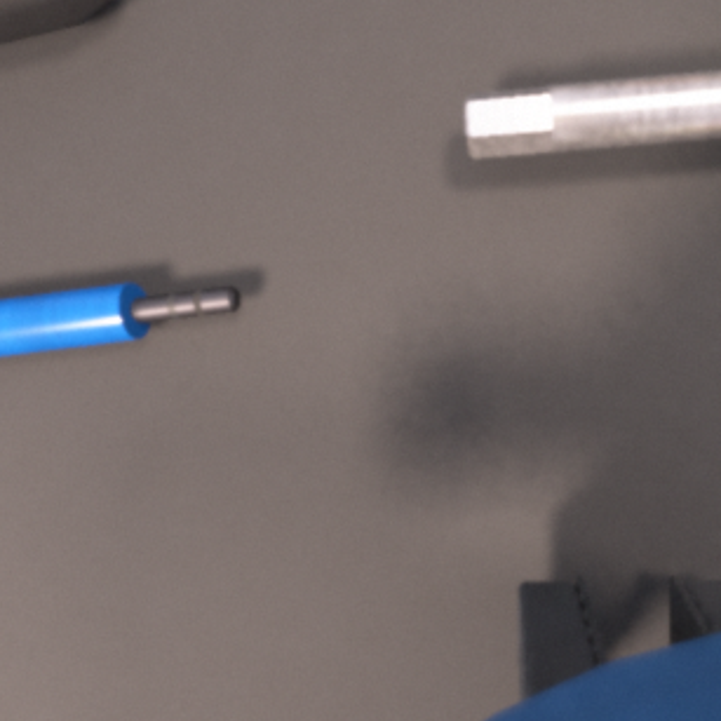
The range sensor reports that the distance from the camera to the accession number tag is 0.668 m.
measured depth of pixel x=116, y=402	0.101 m
